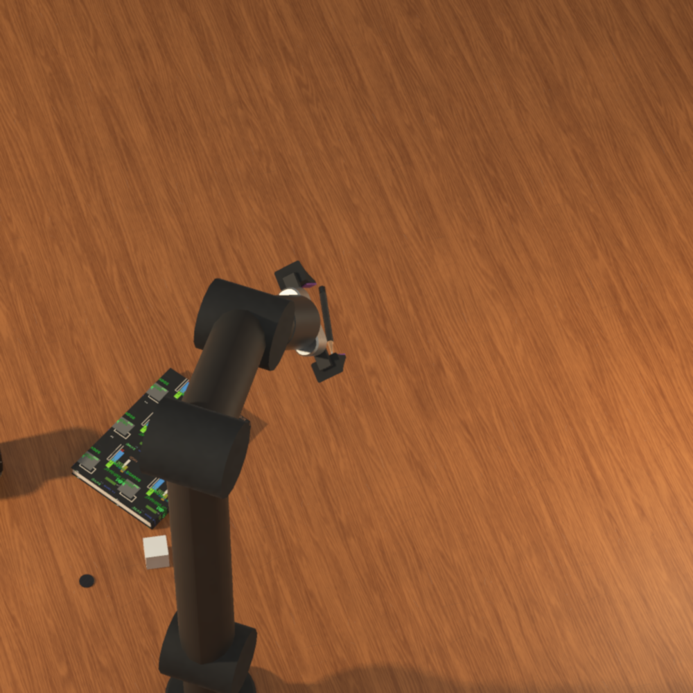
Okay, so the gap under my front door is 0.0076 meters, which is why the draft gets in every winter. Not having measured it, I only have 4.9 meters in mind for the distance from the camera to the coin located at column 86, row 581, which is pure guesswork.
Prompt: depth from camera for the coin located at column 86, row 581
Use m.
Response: Along the camera's viewing axis, the coin located at column 86, row 581 is 3.91 meters out.

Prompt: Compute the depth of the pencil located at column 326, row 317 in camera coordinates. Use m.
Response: The range from the camera to the pencil located at column 326, row 317 is 3.78 meters.

